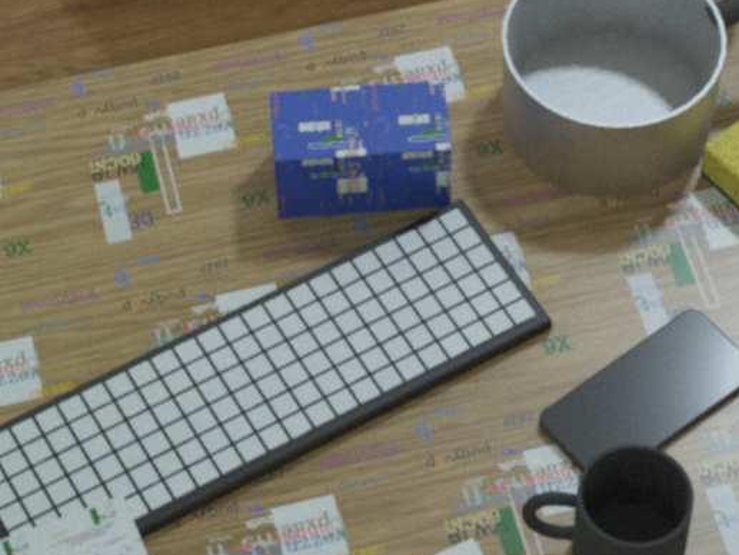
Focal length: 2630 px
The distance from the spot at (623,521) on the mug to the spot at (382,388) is 20 centimeters.
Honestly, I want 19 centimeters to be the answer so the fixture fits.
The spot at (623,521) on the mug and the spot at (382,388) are 20 centimeters apart.
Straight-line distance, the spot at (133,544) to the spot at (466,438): 32 centimeters.
